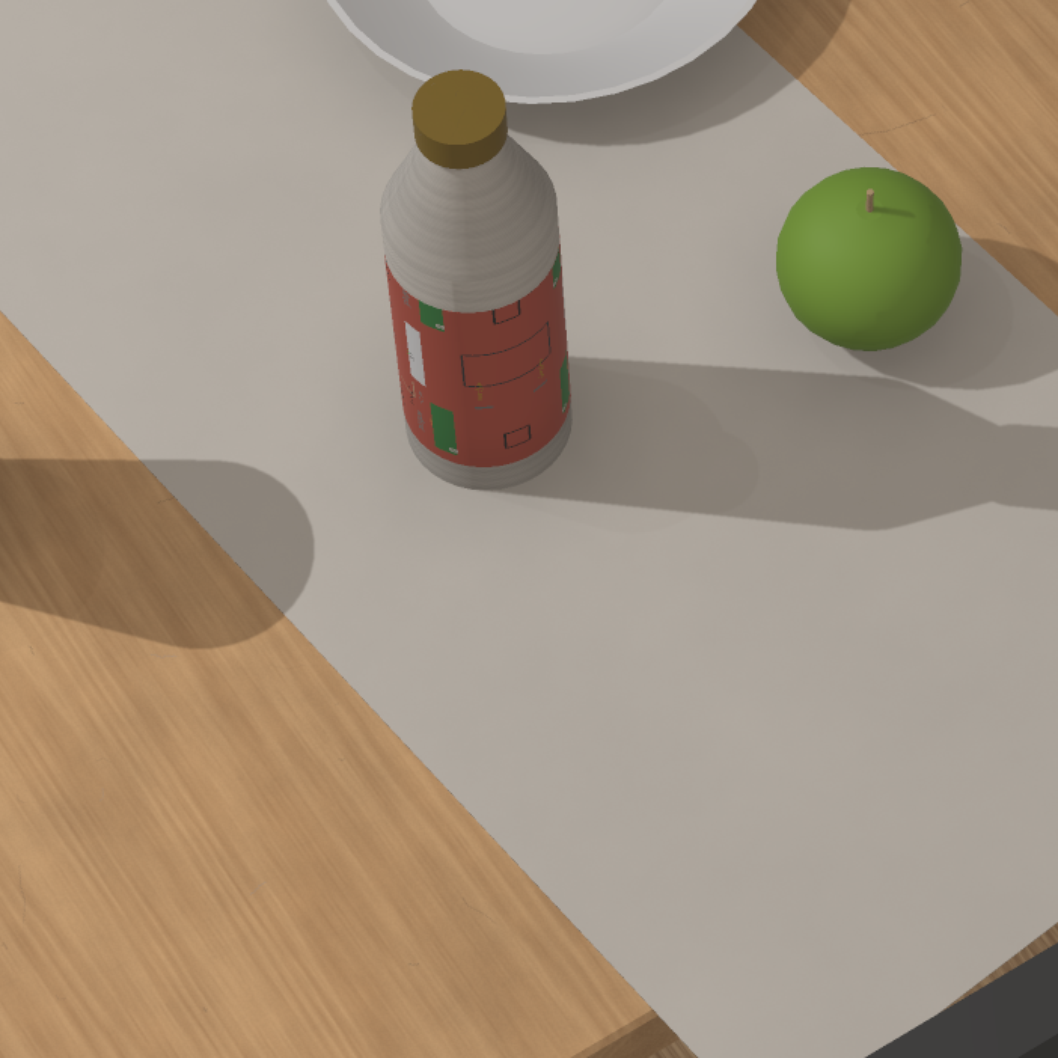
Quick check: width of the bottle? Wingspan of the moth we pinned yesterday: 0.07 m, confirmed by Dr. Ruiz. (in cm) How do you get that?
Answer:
Depth ~ 162.2 cm
Edges: (388, 286), (561, 273)
Span in the image = sqrt((561 - 388)**2 + (286 - 273)**2) = 173 px
Focal length ~ 4930 px
True span = depth * span in the image / focal length = 162.2 * 173 / 4930 = 5.7 cm
